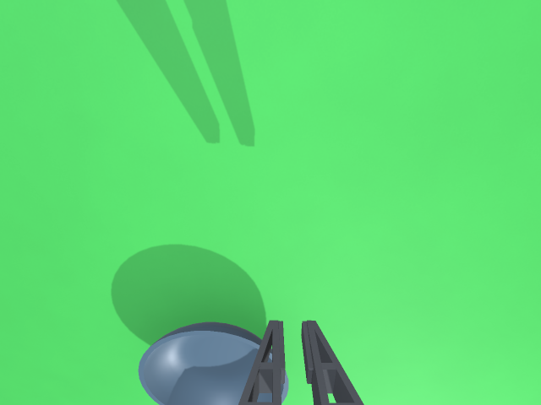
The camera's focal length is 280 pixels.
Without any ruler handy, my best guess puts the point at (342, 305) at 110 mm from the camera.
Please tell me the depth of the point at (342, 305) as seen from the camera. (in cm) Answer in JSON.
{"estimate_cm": 16.3}

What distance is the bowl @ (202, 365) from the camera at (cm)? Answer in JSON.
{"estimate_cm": 18.5}

